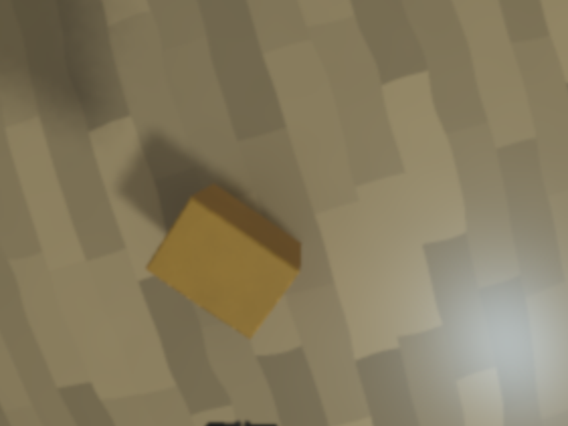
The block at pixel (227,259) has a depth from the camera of 19.5 centimetres.
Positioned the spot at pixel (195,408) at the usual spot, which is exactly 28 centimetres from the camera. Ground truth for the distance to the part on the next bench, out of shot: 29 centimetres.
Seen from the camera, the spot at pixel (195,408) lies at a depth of 28 centimetres.
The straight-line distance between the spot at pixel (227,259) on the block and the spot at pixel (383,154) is 9.6 centimetres.
